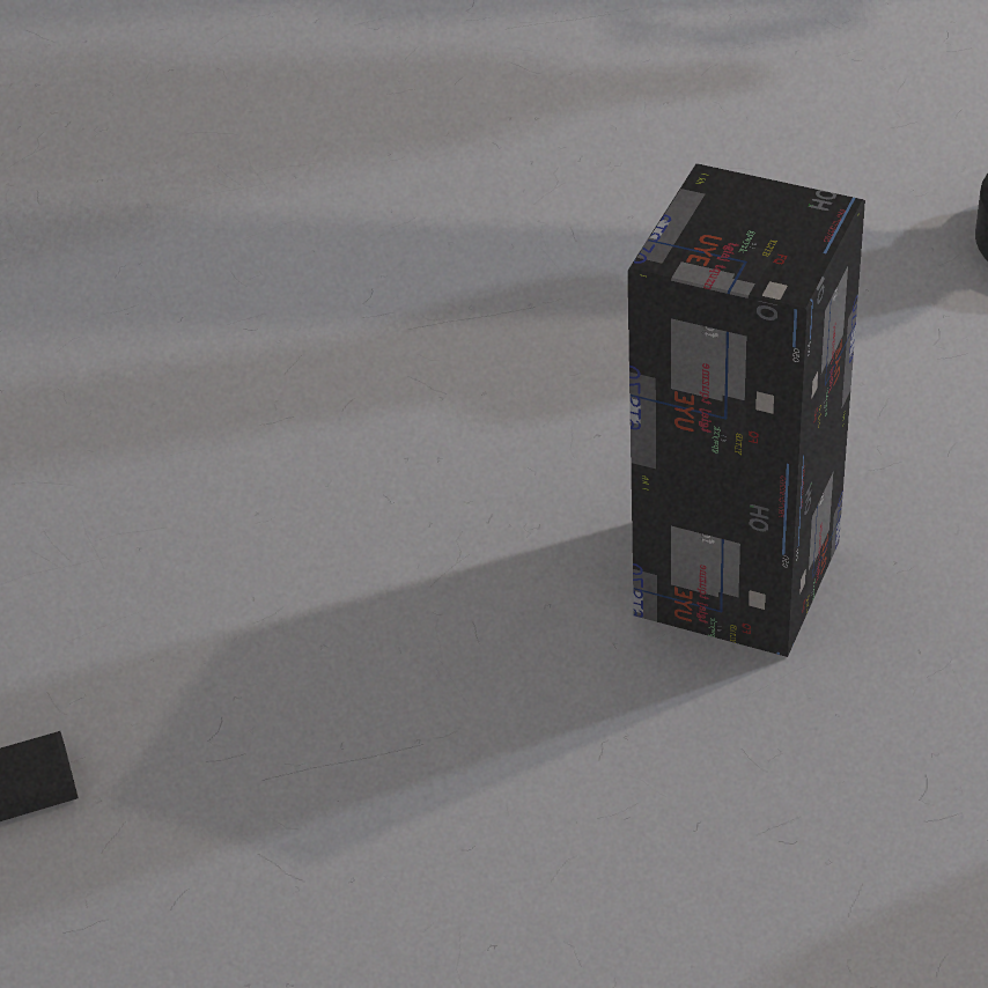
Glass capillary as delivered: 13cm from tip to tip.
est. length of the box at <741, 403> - 19.8cm
